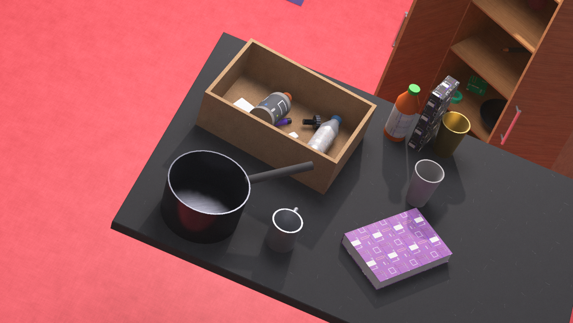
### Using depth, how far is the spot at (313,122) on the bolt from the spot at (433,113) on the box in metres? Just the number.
0.32

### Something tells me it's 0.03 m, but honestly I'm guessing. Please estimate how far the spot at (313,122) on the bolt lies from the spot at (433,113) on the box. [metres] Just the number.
0.32

